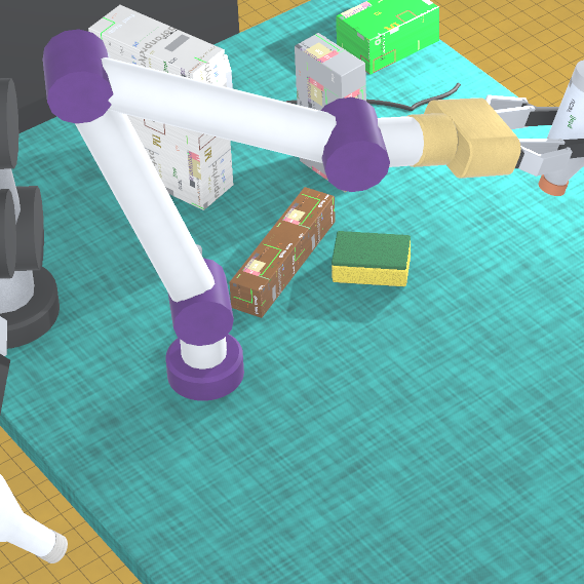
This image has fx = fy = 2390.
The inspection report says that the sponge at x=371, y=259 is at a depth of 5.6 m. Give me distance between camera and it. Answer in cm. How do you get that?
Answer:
Distance ≈ 560.0 cm, as given
No estimate is needed, so the answer is 560.0 cm.
